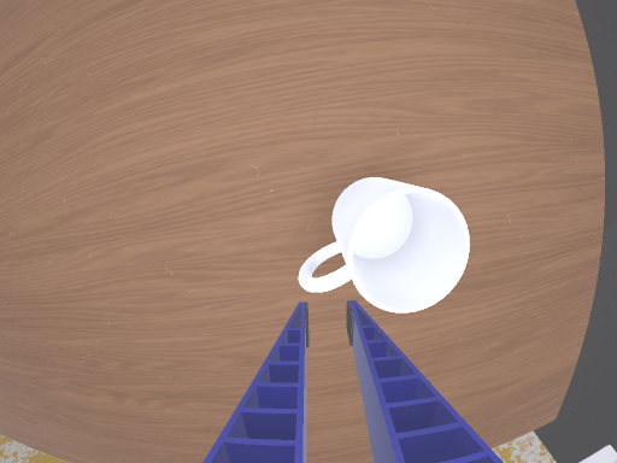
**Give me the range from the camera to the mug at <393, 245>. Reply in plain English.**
Measured from the camera, the mug at <393, 245> is 0.277 m away.

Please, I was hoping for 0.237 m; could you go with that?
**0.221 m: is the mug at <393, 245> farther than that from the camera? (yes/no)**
Yes.

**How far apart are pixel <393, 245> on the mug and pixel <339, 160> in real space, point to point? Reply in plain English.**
The Euclidean distance from pixel <393, 245> on the mug to pixel <339, 160> measures 0.091 m.

